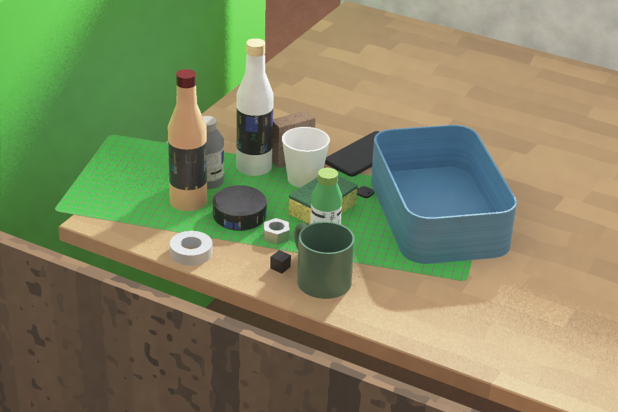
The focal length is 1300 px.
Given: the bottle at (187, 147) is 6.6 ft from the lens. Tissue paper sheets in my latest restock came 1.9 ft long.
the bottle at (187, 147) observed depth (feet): 6.6
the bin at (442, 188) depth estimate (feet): 7.1
